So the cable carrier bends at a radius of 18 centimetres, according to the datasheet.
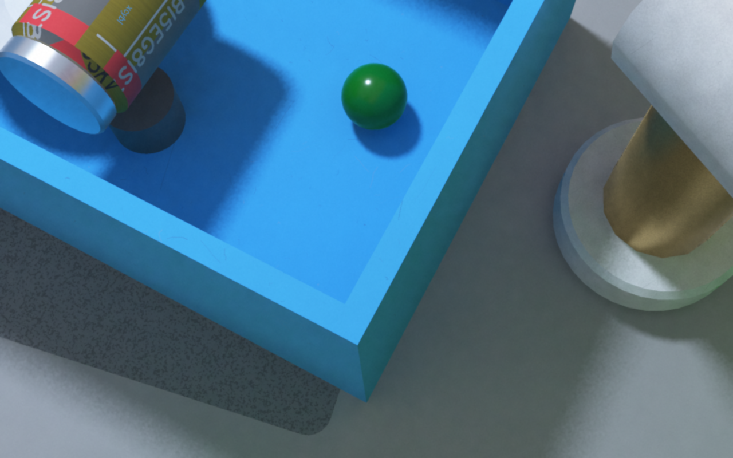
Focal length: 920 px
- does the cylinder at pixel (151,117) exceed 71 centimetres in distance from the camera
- no
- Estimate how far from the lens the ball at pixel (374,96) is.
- 57 centimetres
